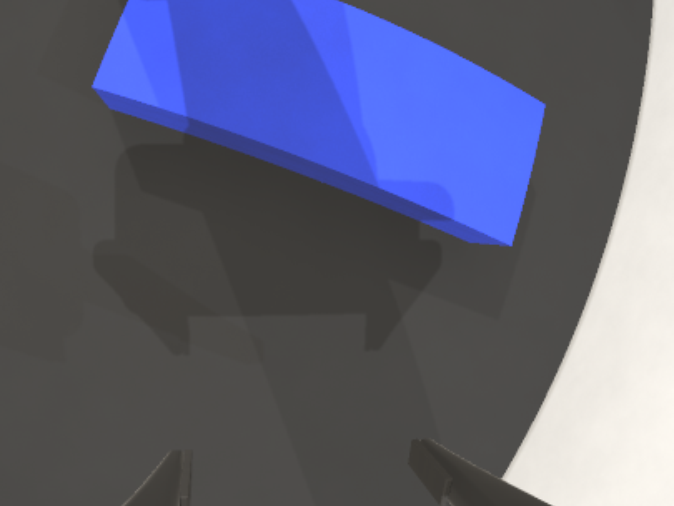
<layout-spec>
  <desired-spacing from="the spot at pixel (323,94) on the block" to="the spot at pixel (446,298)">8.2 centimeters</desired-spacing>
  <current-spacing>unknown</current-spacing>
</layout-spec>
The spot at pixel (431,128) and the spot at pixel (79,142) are 13.4 centimeters apart.
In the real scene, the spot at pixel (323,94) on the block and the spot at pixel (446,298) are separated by 10.4 centimeters, point to point.
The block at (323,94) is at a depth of 16.1 centimeters.
